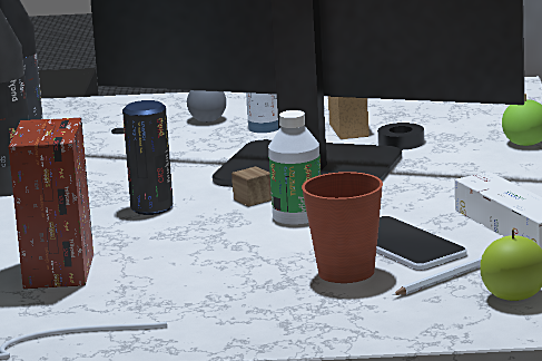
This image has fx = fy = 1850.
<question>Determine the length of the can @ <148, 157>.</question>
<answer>~0.14 meters</answer>
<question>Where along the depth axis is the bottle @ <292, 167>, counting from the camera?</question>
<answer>~2.2 meters</answer>
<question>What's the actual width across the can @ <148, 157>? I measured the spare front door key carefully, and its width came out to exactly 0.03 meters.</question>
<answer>~0.05 meters</answer>
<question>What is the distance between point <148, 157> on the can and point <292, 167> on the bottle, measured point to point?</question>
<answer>~0.18 meters</answer>
